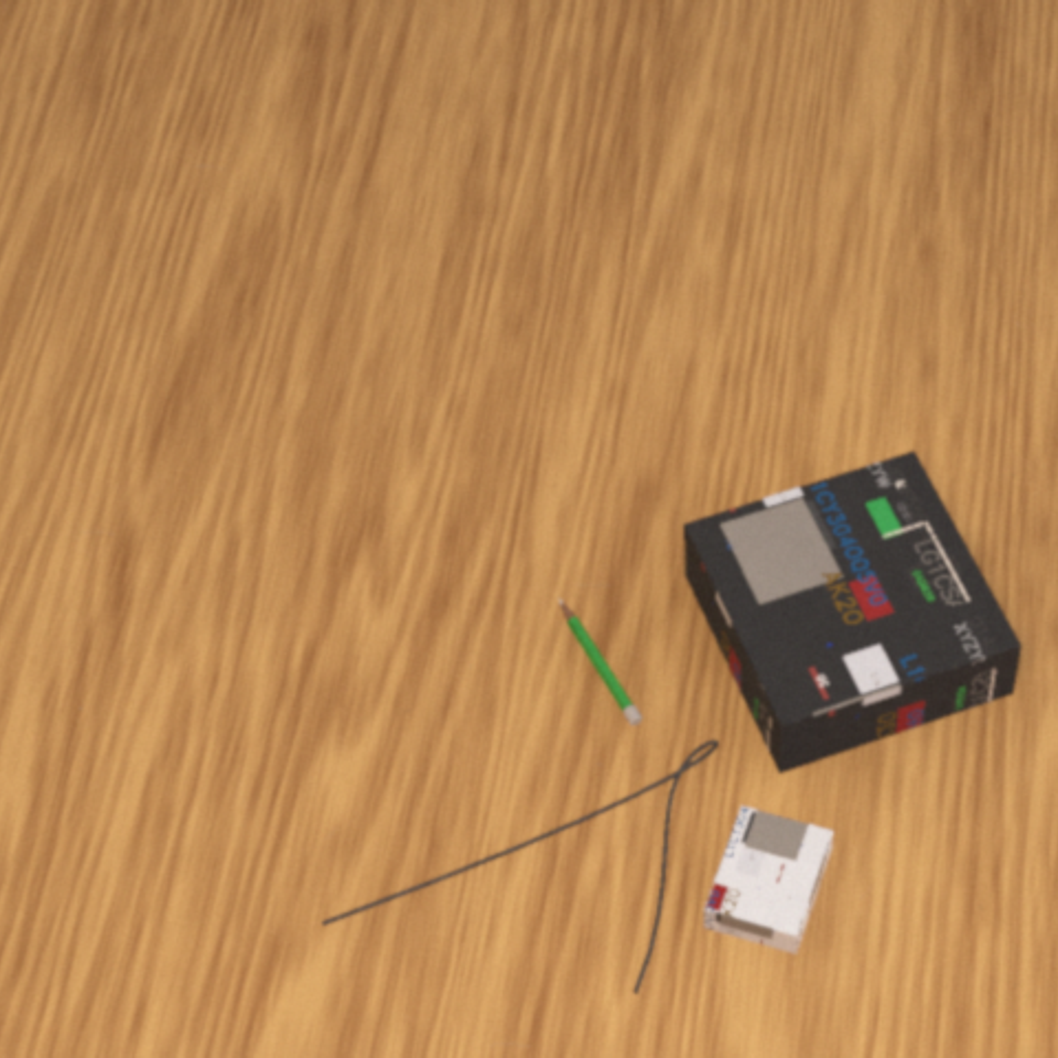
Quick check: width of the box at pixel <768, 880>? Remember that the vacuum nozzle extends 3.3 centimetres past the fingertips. The box at pixel <768, 880>: about 7 centimetres.
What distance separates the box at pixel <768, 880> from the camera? About 197 centimetres from the camera.
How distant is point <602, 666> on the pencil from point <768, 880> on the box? 22 centimetres or so.
